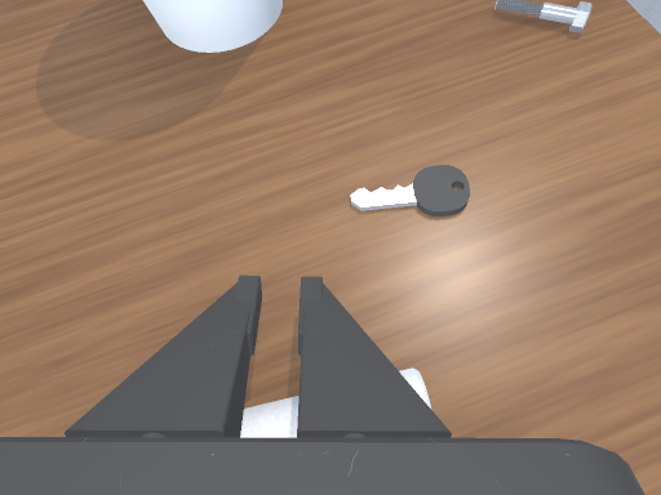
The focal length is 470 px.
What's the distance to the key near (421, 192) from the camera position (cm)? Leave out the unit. 15.6
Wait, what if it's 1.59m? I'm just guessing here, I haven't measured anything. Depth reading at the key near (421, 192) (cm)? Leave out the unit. 15.6
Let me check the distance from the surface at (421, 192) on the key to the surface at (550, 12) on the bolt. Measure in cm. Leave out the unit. 9.7
